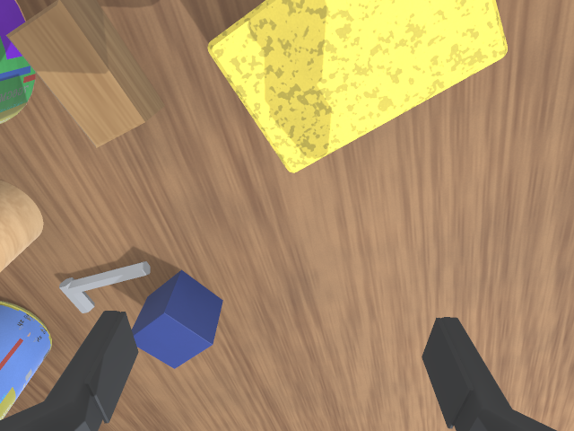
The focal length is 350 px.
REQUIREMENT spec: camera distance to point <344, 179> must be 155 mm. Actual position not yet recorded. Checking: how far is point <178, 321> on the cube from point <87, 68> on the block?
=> 135 mm
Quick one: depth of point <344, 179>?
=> 190 mm
